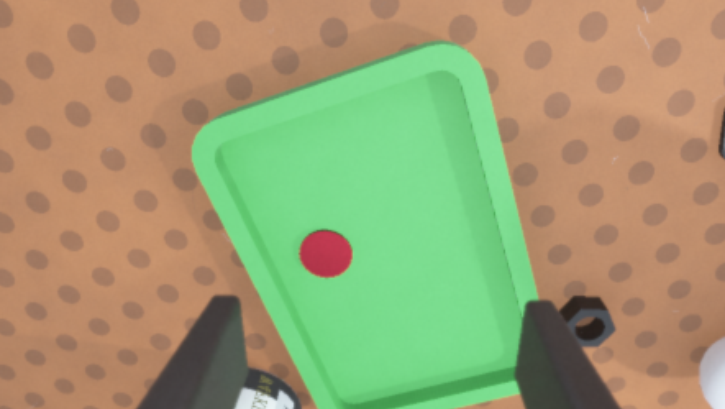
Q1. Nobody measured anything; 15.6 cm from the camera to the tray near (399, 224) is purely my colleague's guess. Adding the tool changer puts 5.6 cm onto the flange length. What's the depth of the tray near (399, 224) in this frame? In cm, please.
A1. It's about 20.4 cm away.

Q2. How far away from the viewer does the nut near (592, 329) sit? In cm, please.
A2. 21.8 cm.

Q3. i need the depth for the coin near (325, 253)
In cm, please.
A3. Estimated at 20.9 cm.

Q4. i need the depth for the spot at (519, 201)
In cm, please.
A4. The spot at (519, 201) sits about 20.1 cm away.

